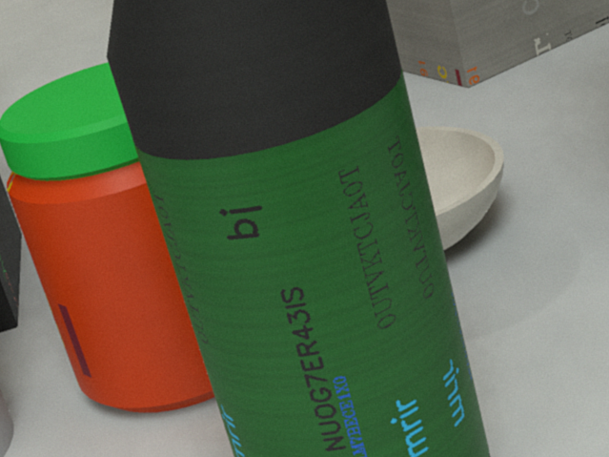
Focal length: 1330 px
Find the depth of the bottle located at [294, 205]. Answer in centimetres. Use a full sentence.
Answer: The distance from the camera to the bottle located at [294, 205] is 26.8 cm.
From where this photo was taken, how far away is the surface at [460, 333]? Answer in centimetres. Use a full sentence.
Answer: Along the camera's viewing axis, the surface at [460, 333] is 31 cm out.
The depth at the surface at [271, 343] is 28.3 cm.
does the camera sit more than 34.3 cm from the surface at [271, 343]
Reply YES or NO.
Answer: NO
